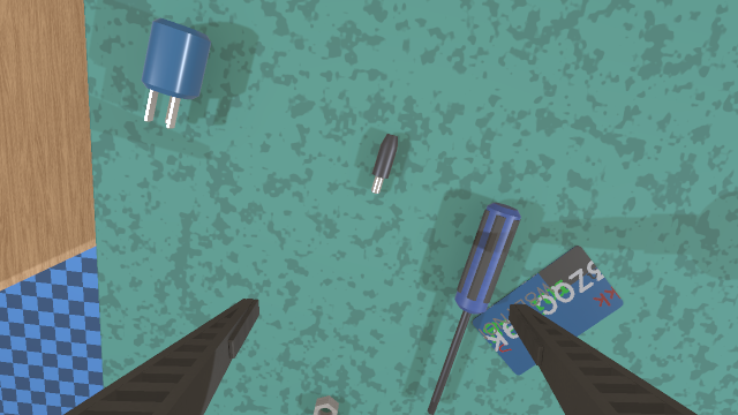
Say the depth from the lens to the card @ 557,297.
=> 0.271m
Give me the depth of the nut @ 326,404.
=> 0.285m
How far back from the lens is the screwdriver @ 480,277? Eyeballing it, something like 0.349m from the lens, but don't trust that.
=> 0.247m
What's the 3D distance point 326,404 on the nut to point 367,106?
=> 0.202m
